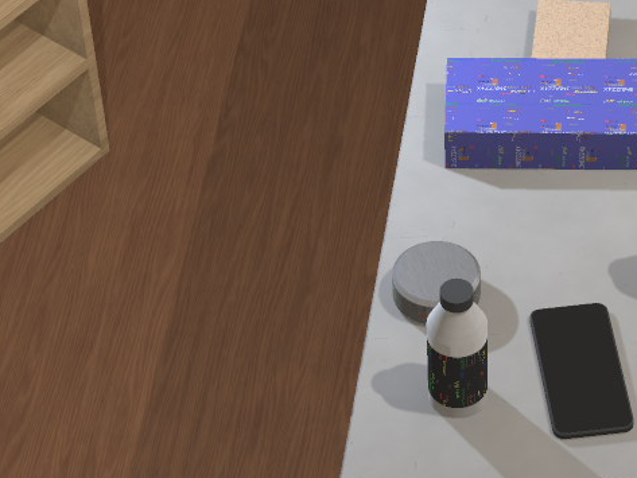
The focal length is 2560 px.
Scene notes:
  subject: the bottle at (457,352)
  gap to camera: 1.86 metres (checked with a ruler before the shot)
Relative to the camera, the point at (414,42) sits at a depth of 3.26 metres.
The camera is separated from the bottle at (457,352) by 1.86 metres.
